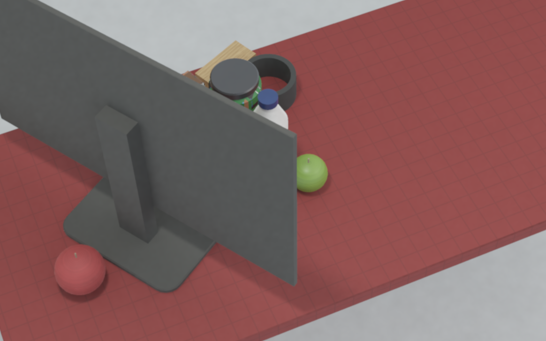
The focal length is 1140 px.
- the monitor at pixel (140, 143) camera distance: 157 centimeters
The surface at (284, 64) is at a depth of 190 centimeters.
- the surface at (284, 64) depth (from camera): 190 centimeters
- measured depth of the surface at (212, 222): 162 centimeters
